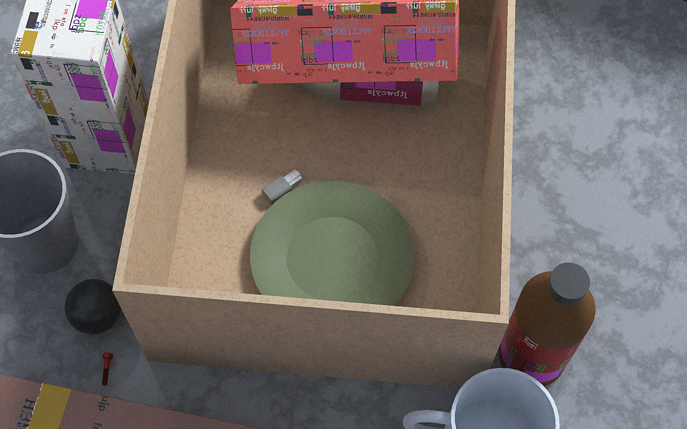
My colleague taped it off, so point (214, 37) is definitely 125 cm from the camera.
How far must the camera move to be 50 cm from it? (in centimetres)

Going by the figure you gave, it's 75 cm.

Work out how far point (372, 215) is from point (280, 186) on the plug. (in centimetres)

I get 10.3 cm.

